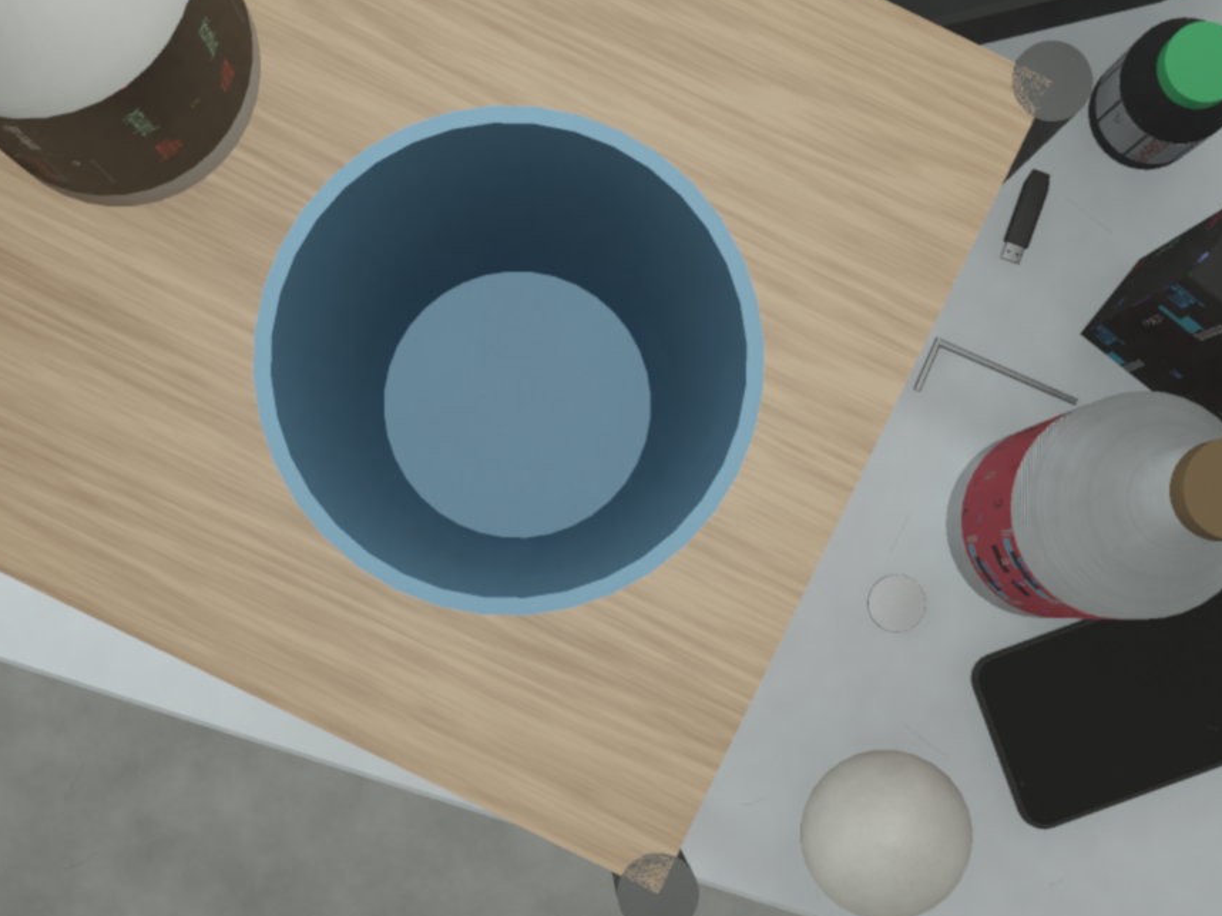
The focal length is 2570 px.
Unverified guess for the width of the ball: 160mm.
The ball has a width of 65mm.
